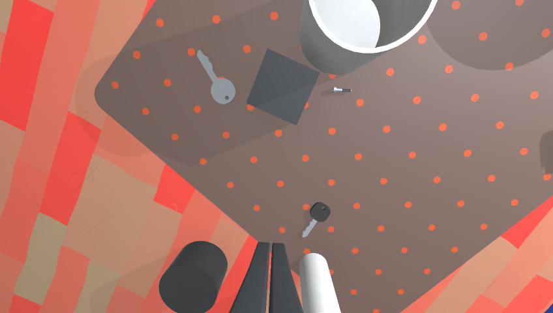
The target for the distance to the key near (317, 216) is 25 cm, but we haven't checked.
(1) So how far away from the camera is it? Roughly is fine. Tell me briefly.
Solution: Somewhere near 24 cm.
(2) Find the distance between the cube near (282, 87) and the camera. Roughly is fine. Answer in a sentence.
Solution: It's roughly 17 cm from the lens.
